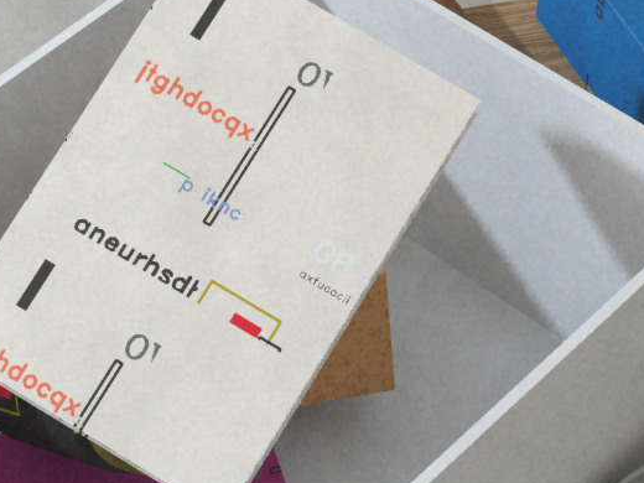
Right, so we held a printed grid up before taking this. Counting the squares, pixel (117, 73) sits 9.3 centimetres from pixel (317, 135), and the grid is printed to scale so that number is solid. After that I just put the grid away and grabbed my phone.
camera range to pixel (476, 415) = 117.9 centimetres
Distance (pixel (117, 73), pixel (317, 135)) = 9.3 centimetres
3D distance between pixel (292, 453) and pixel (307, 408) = 3 centimetres
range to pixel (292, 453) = 116 centimetres
